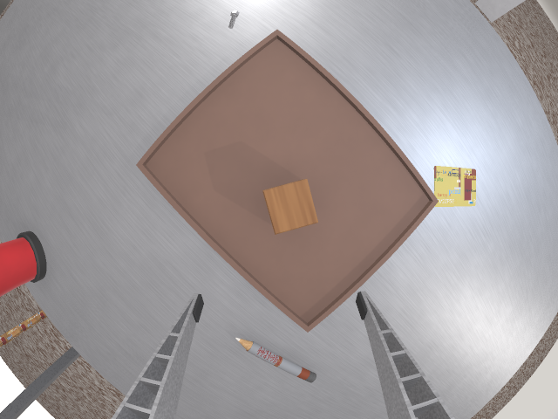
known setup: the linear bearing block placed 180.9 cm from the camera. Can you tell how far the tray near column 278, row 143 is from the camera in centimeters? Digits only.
25.8
